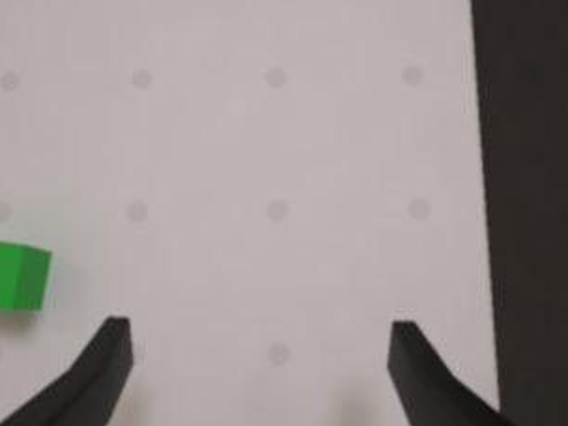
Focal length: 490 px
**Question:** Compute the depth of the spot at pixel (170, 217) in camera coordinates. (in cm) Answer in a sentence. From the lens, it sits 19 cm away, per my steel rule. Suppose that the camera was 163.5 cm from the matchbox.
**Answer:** The depth is 19 cm.

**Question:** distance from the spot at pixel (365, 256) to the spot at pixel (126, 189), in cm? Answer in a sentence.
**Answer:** I get 9.7 cm.

